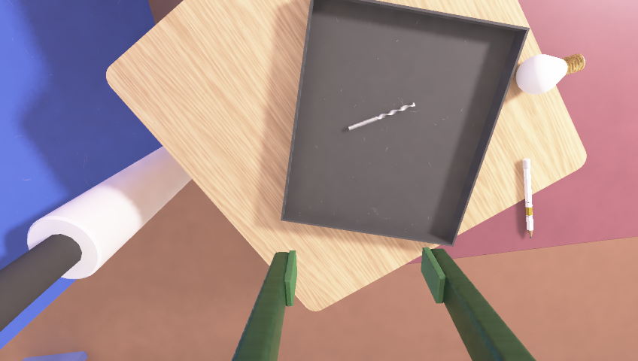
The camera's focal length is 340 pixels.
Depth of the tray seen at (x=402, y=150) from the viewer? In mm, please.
379
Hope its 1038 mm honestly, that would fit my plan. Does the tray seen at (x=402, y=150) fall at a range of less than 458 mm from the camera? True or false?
true
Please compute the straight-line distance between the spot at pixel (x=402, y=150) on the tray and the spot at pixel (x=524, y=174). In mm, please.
142
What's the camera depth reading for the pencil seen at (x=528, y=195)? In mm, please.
392
